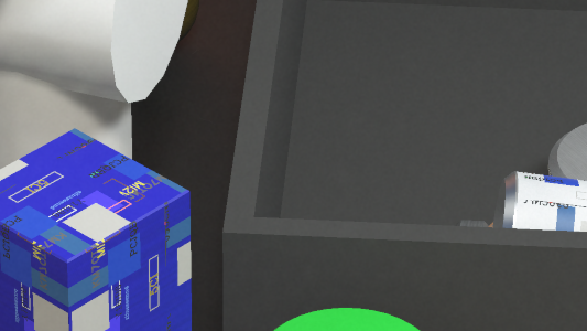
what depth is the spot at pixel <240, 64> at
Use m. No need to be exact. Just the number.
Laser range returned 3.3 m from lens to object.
3.3

